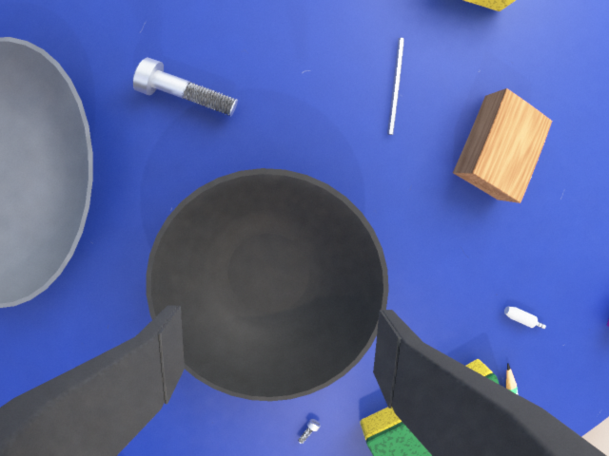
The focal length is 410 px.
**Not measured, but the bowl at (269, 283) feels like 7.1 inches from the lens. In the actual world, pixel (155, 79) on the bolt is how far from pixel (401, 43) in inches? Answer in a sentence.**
The distance from pixel (155, 79) on the bolt to pixel (401, 43) is 6.3 inches.

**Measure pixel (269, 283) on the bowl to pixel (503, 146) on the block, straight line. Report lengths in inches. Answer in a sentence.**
A string stretched from pixel (269, 283) on the bowl to pixel (503, 146) on the block would measure 6.9 inches.

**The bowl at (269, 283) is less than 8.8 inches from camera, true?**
no

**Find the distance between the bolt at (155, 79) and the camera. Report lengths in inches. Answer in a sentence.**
The camera is separated from the bolt at (155, 79) by 9.1 inches.

